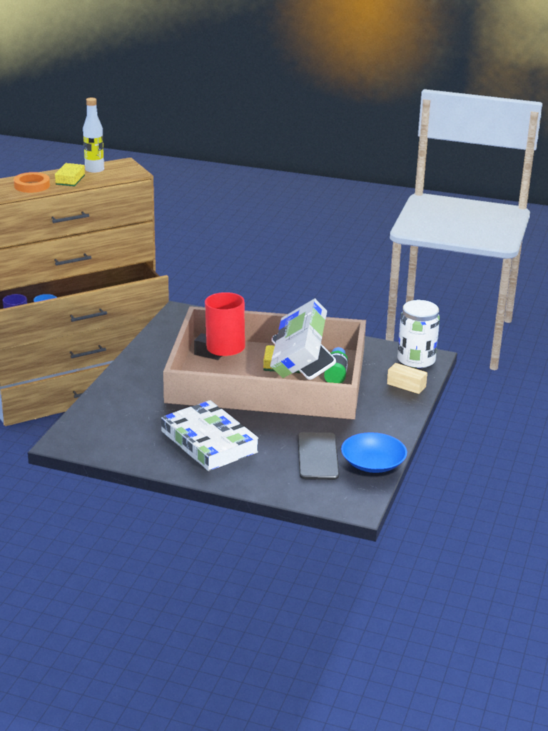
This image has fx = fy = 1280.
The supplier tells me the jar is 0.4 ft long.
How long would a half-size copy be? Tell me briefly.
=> It works out to 0.2 ft.
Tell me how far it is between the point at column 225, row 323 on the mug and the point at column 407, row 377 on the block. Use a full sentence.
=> In the real scene, the point at column 225, row 323 on the mug and the point at column 407, row 377 on the block are separated by 1.1 ft, point to point.
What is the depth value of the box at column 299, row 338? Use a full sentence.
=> The box at column 299, row 338 sits 7.2 ft from the camera.
